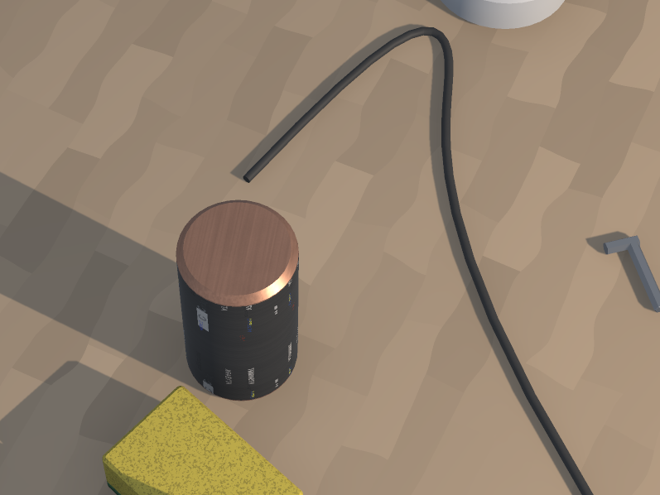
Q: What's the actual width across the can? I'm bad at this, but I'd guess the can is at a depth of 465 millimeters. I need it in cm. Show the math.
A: Distance ≈ 95.0 cm
Opposite edges: (180, 300), (297, 300)
Apparent size = 297 − 180 = 117 px
Focal length ≈ 1750 px
True size = distance × apparent size / focal length = 95.0 × 117 / 1750 = 6.4 cm
